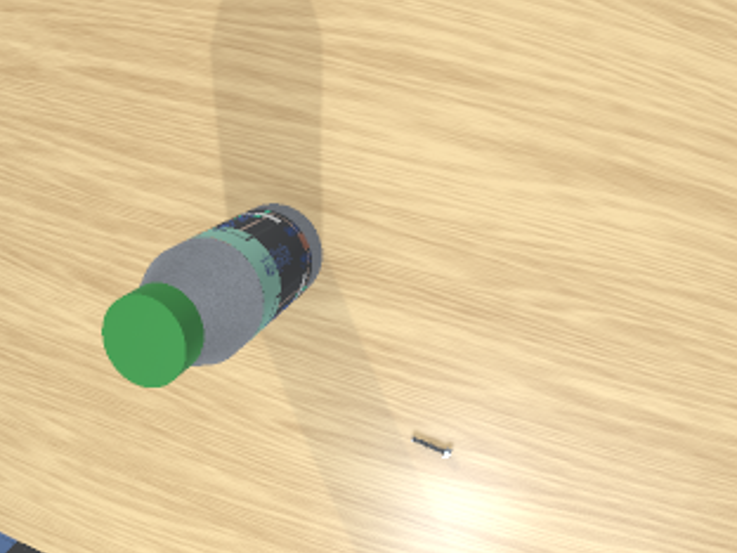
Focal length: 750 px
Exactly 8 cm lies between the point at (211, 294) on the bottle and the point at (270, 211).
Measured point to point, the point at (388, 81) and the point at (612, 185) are 10 cm apart.
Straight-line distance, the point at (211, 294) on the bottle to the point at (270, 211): 8 cm.
